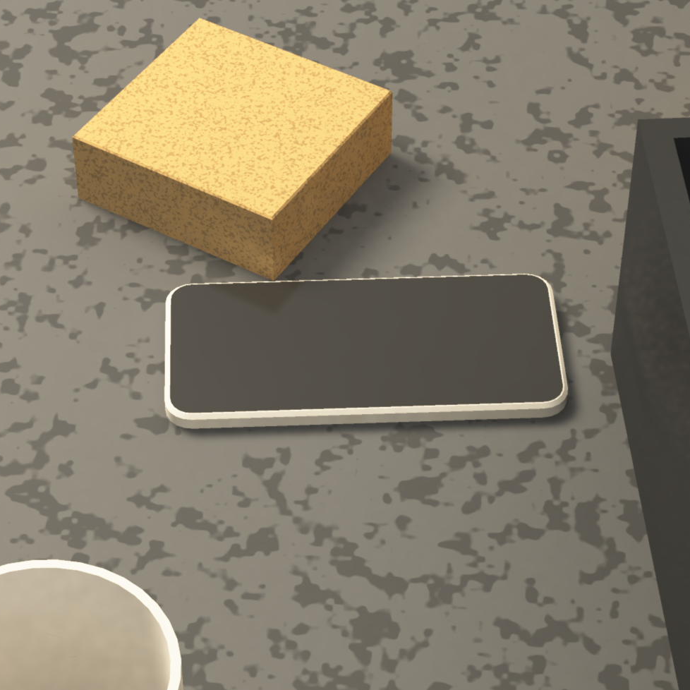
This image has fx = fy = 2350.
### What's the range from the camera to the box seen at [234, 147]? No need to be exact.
38 inches.

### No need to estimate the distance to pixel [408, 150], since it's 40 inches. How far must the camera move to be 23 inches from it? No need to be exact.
17 inches.

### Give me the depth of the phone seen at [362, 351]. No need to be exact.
36 inches.

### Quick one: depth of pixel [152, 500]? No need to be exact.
34 inches.

